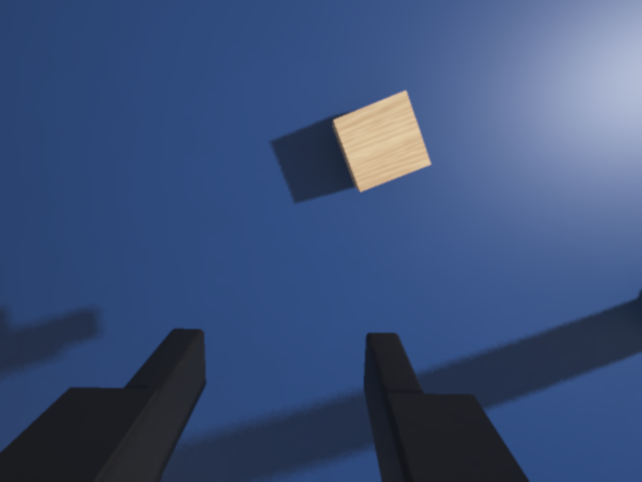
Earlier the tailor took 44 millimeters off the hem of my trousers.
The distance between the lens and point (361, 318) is 360 millimeters.
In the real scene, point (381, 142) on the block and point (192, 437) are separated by 313 millimeters, point to point.
